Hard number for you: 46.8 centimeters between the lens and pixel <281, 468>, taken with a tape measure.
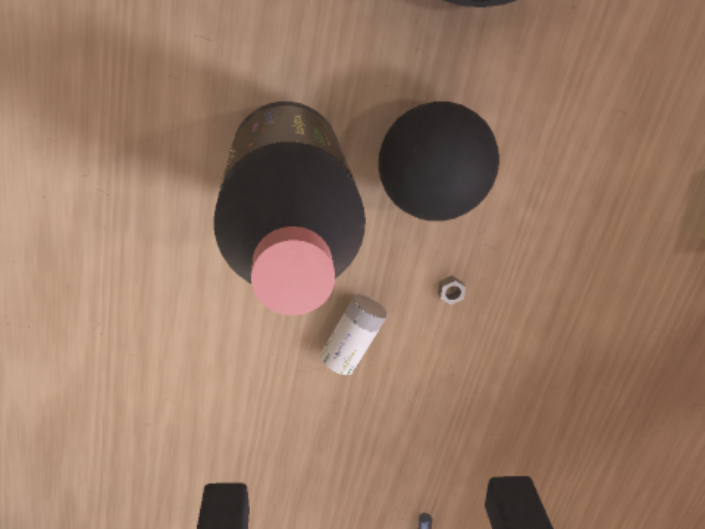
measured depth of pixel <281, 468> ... 46.8 centimeters
